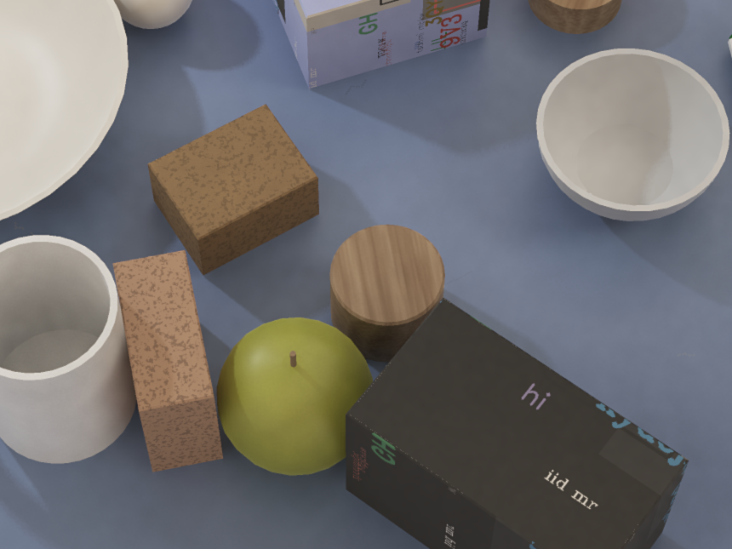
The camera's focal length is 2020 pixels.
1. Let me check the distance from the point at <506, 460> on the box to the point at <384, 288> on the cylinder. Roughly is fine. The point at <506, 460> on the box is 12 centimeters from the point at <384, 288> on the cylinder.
12 centimeters.
